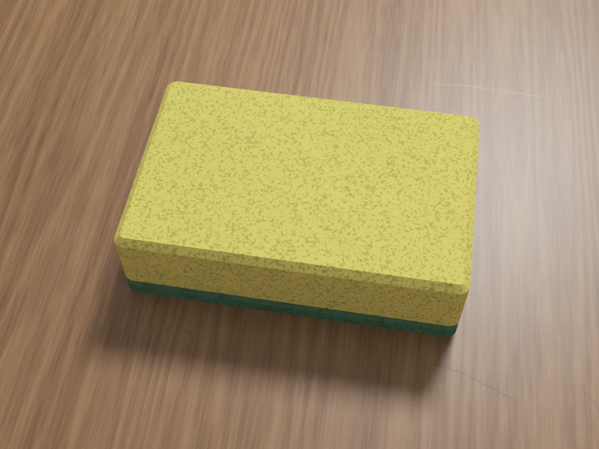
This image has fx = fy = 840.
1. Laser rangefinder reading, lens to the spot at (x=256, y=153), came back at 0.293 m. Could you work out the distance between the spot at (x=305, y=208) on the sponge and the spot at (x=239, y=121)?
around 0.045 m
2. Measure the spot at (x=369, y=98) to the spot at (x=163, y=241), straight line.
around 0.122 m
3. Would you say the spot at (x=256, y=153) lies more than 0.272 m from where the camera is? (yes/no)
yes
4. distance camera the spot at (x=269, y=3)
around 0.385 m
